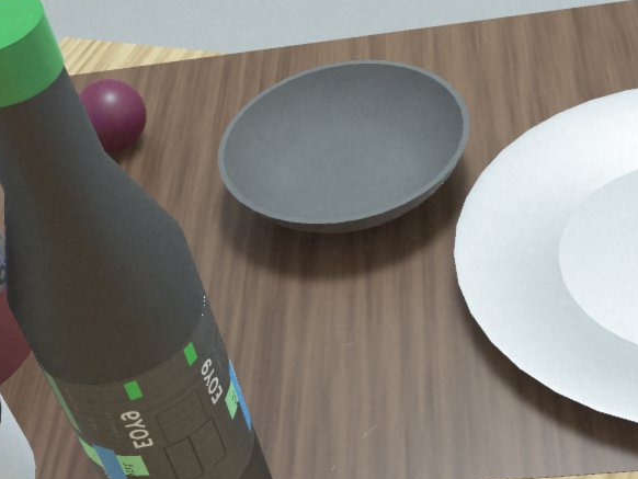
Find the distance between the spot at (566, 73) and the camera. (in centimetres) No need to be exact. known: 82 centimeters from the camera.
82 centimeters
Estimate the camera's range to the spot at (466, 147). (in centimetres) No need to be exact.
78 centimeters
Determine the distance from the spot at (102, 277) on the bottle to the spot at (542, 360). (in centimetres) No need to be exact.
26 centimeters
